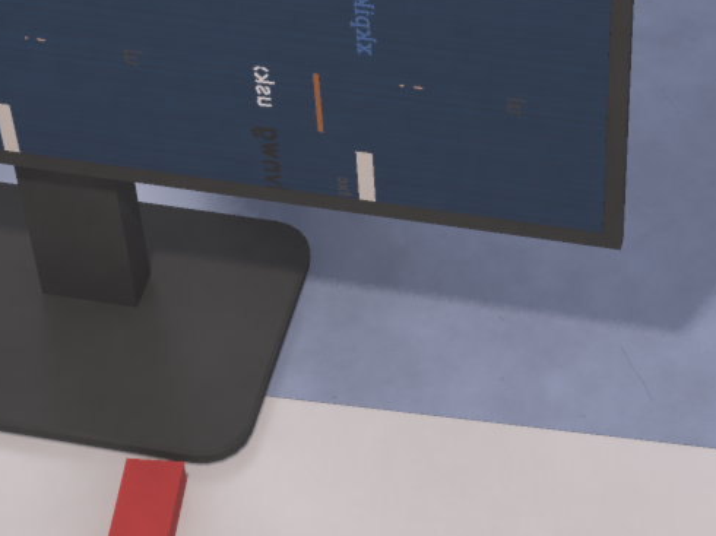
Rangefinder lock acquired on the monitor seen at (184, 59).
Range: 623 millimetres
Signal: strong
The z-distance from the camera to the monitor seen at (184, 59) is 623 millimetres.
